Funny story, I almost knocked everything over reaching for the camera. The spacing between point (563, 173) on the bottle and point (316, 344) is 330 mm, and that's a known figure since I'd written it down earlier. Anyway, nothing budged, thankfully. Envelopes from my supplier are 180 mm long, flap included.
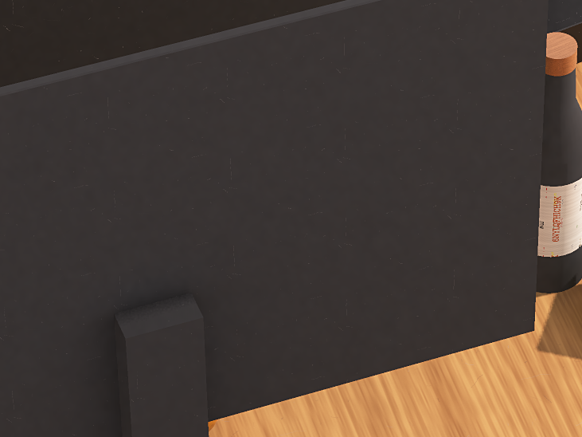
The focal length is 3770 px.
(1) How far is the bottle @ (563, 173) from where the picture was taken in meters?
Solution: 3.01 m
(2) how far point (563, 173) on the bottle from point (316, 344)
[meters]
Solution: 0.33 m
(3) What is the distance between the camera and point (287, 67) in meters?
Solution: 2.58 m
